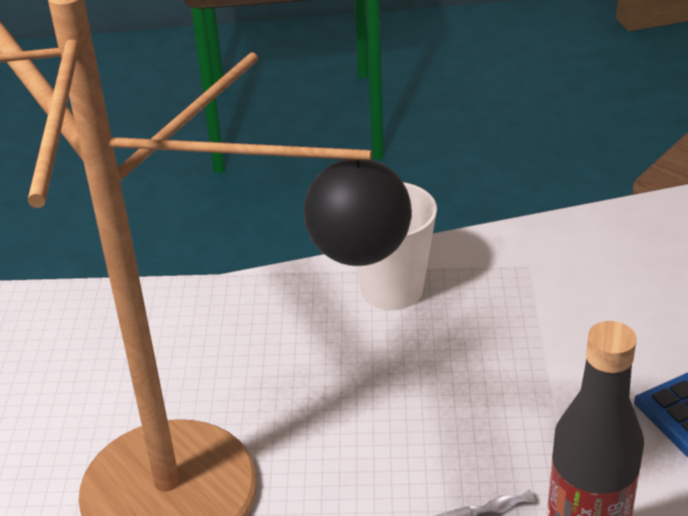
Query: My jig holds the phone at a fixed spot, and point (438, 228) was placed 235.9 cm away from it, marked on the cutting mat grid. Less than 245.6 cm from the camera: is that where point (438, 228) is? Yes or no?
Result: yes
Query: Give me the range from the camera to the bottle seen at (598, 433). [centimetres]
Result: 69.8 cm
